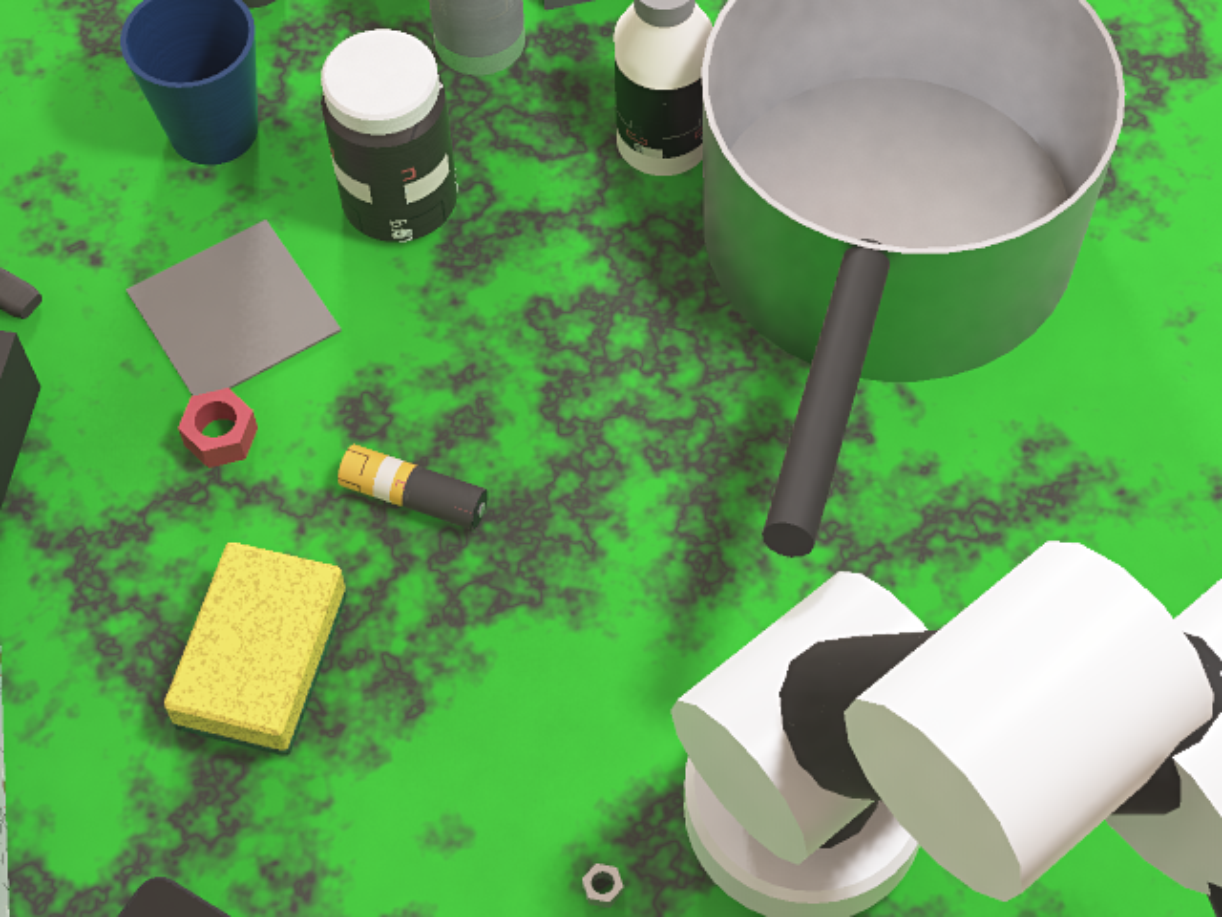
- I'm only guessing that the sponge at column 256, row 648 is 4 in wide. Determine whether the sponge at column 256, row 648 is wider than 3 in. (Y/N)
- N
